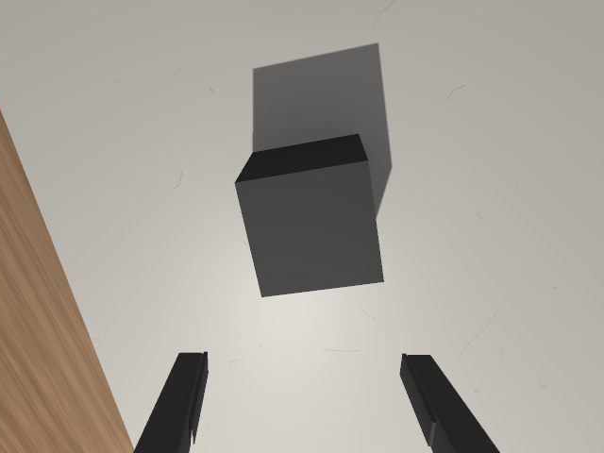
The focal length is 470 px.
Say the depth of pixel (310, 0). I'd say 0.209 meters.
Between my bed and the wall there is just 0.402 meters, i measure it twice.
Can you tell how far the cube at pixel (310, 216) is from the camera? The depth is 0.191 meters.
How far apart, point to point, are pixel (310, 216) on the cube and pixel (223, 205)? Estimated: 0.072 meters.
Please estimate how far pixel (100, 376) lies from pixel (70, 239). Approximately 0.096 meters.
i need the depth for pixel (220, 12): About 0.212 meters.
